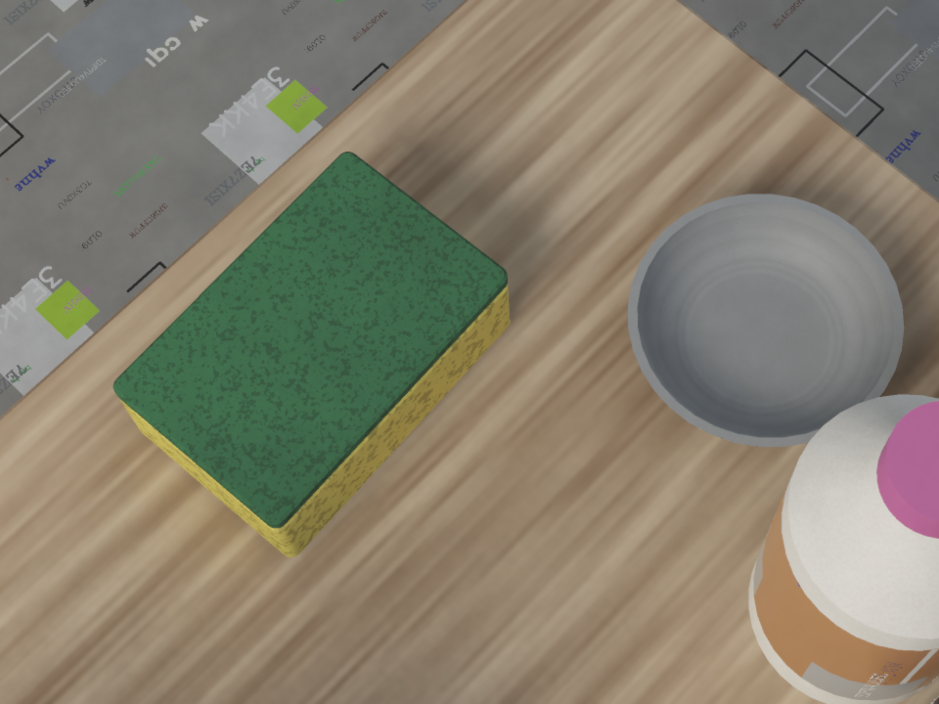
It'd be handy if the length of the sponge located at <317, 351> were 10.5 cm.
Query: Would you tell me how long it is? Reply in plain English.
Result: Maybe 10.8 cm.
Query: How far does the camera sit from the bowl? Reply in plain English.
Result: 56.1 cm.
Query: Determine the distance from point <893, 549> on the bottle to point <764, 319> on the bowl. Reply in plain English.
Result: Somewhere around 15.6 cm.
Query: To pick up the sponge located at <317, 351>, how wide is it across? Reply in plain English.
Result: It measures about 7.6 cm.
